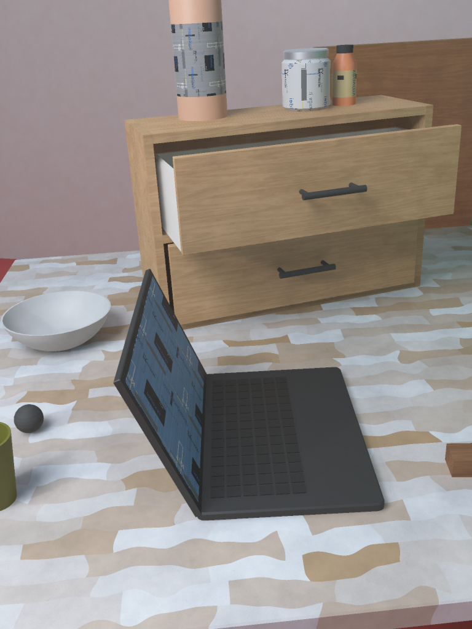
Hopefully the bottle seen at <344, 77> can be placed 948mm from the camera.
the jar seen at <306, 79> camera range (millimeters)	1148
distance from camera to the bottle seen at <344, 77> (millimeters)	1194
